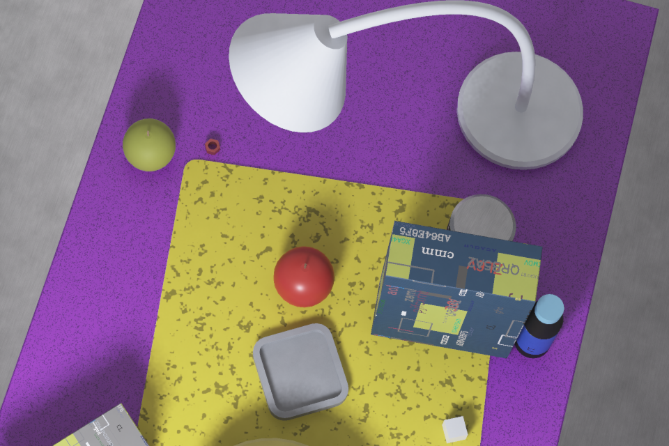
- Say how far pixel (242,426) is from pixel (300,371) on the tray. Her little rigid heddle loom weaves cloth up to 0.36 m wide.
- I get 0.09 m.
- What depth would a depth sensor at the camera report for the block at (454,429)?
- Around 2.03 m.
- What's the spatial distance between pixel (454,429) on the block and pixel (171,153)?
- Estimated: 0.46 m.
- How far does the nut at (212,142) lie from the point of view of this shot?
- Maybe 2.16 m.
